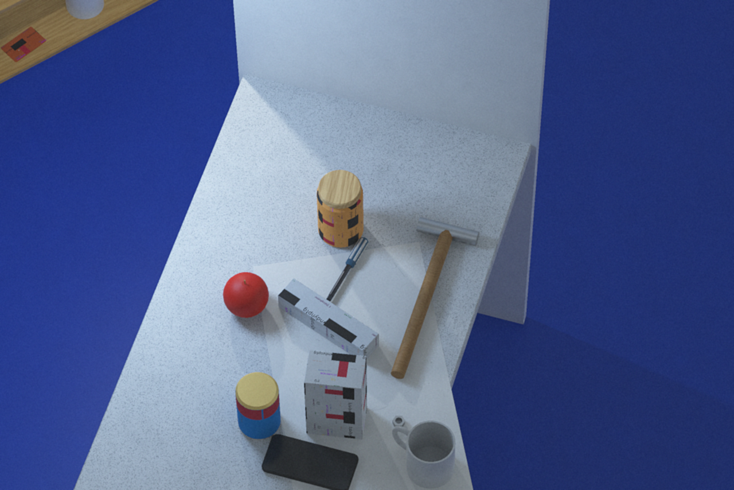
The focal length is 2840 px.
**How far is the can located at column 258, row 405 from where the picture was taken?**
about 480 cm

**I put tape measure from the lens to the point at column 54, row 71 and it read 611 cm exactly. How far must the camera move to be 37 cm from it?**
574 cm

